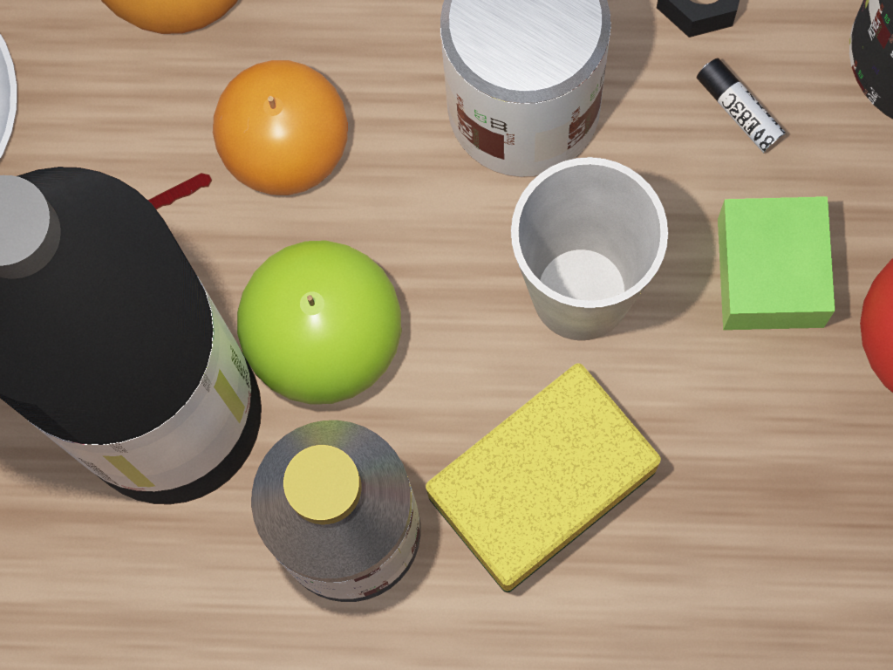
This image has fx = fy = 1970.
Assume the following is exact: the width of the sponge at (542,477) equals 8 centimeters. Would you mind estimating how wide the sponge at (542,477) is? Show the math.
Real size = 8.0 cm (given)
No estimate is needed, so the answer is 8.0 cm.
